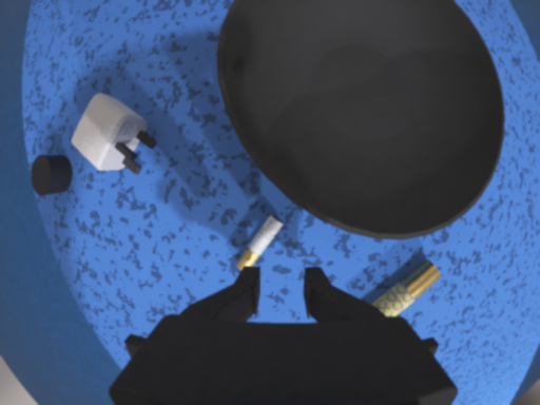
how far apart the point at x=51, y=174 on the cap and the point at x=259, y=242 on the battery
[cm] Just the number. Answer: 18.1
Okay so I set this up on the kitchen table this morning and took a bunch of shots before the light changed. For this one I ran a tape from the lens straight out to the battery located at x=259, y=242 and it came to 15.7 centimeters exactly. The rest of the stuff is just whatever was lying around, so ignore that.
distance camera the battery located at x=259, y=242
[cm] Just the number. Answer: 15.7
